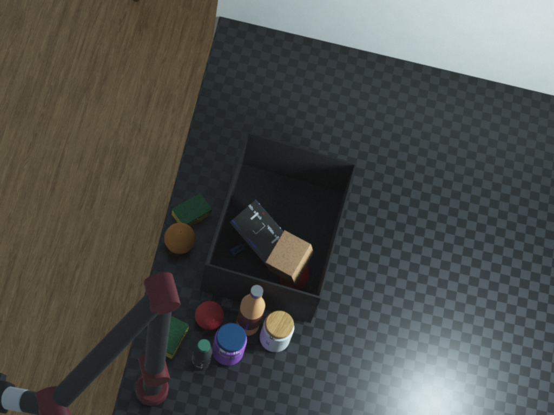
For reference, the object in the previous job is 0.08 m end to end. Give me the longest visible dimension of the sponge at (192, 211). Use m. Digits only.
0.1

